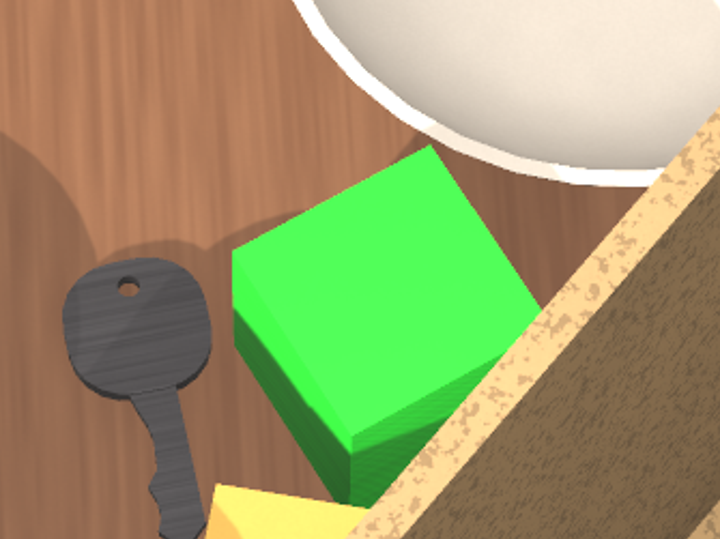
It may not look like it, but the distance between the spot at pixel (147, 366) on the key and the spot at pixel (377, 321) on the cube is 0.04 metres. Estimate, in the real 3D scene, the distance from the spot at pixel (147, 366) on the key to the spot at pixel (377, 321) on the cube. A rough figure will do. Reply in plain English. I get 0.04 metres.
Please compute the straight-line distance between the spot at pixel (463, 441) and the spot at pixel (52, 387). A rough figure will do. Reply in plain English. 0.15 metres
